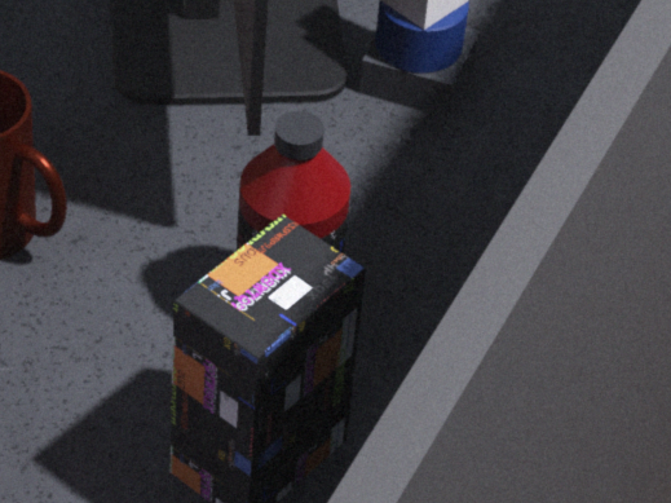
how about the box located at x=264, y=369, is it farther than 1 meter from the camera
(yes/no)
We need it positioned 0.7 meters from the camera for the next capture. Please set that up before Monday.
yes

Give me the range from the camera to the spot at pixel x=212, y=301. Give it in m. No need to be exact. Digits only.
1.3

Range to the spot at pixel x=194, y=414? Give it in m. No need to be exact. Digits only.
1.4

